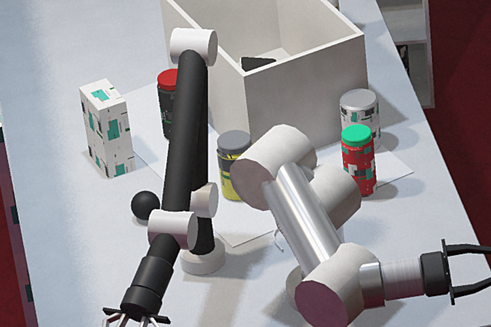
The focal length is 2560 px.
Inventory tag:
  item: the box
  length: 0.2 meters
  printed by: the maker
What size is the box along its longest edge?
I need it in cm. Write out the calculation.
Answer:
Physical size ≈ 20.0 cm (given)
Answer: 20.0 cm
